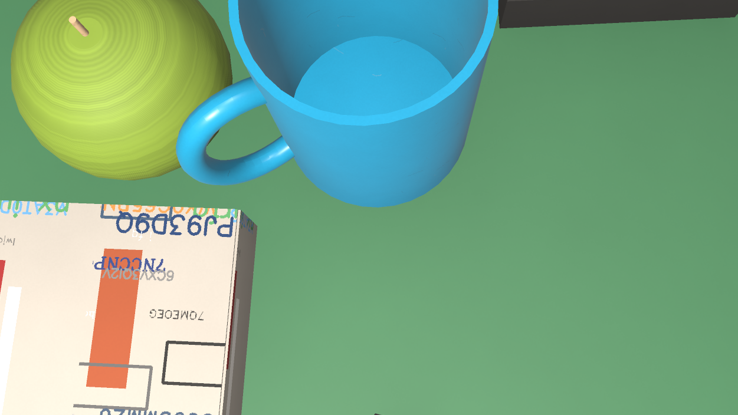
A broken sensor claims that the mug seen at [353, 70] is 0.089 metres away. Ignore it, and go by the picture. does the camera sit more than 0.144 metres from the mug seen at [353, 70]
Yes.
